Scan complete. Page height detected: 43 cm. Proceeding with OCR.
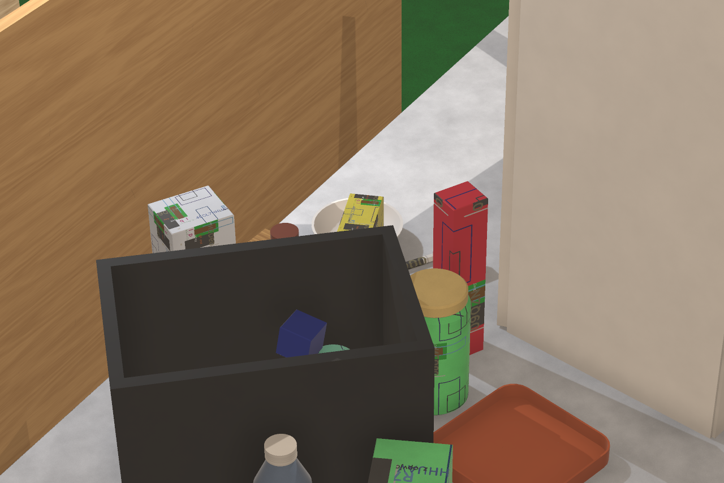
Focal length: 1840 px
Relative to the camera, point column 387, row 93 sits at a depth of 309 cm.
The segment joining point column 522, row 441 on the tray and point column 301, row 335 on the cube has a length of 27 cm.
